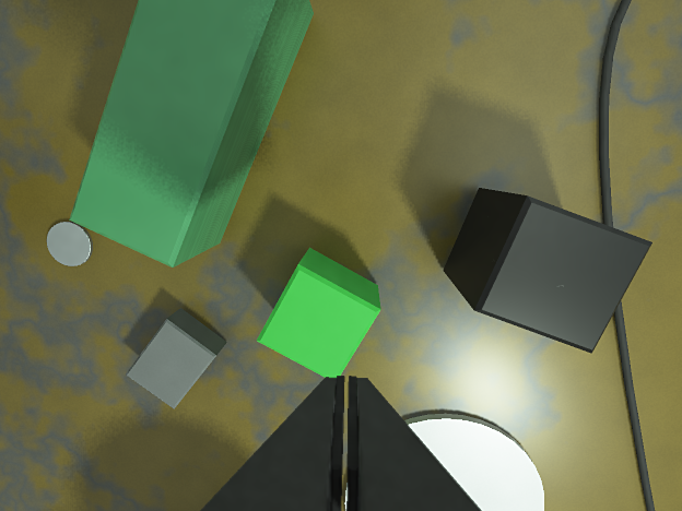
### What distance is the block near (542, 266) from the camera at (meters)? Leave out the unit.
0.118

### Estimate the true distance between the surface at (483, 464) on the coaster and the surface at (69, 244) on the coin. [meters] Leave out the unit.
0.21

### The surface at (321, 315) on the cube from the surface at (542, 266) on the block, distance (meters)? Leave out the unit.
0.073

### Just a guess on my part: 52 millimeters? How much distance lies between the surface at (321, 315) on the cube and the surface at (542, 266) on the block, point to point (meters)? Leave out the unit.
0.073

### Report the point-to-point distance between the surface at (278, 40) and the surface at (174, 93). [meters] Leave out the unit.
0.037

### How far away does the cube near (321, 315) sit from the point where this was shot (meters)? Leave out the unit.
0.145

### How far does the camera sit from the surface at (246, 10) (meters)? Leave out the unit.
0.113

